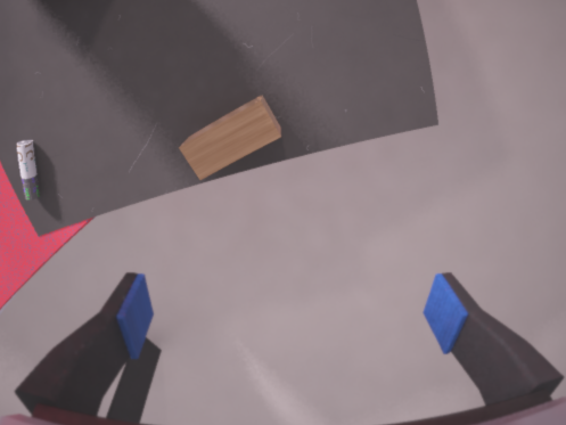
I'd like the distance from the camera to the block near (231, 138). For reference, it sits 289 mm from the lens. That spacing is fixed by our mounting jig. 289 mm
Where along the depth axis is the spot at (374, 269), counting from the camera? 1764 mm
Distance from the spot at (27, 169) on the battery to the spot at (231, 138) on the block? 247 mm
